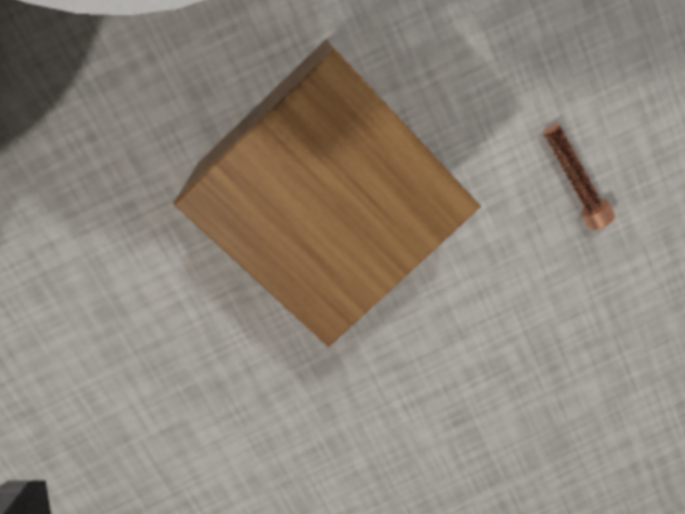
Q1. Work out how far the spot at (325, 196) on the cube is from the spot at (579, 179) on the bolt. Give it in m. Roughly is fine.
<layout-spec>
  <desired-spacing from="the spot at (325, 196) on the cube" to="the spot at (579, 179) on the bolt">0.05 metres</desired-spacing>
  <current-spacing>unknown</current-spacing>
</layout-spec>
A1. About 0.09 metres

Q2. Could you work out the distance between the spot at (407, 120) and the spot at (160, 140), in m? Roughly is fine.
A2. About 0.07 metres

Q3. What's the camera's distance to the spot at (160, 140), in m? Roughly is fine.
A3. About 0.23 metres

